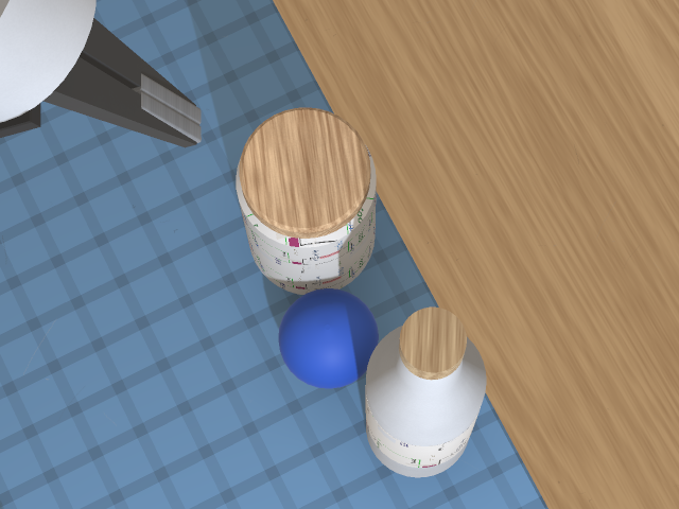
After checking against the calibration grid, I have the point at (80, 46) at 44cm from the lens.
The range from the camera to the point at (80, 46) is 44cm.
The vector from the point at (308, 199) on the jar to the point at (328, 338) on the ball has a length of 7cm.
